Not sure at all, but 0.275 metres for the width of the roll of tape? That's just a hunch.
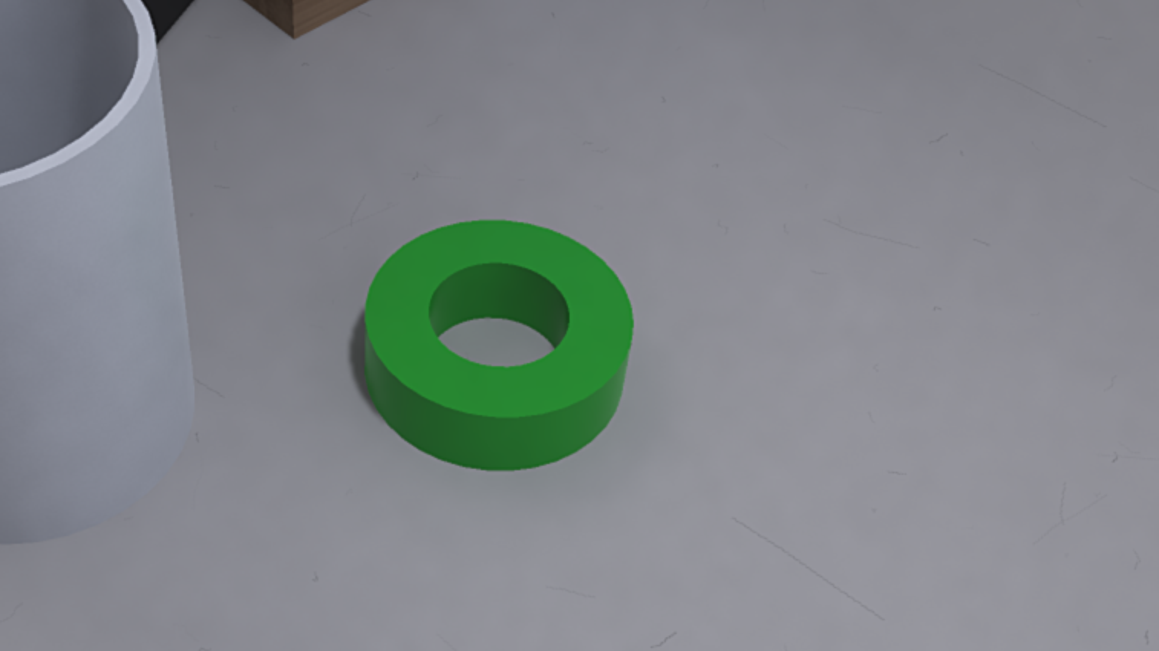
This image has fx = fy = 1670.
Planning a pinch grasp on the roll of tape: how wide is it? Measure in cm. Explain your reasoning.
Distance from the camera: about 37.1 cm
Opposite edges: (365, 337), (628, 353)
Size in pixels = sqrt((628 - 365)^2 + (353 - 337)^2) = 263 px
Physical size = distance from the camera * size in pixels / focal length = 37.1 * 263 / 1670 = 5.8 cm
